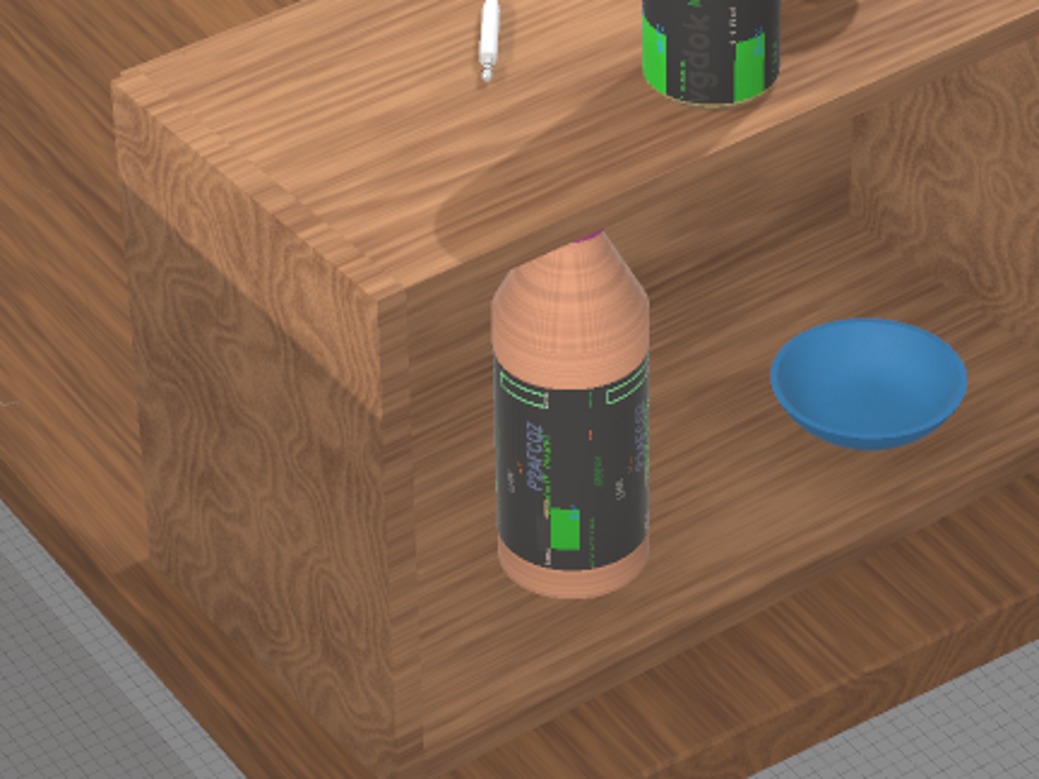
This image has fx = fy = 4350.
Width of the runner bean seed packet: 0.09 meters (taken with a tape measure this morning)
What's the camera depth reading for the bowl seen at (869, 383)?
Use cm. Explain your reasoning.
Actual size ~ 8.3 cm
Endpoints: (773, 383), (965, 383)
Size in the image = 965 - 773 = 192 px
Depth = focal length * actual size / size in the image = 4350 * 8.3 / 192 = 188.0 cm
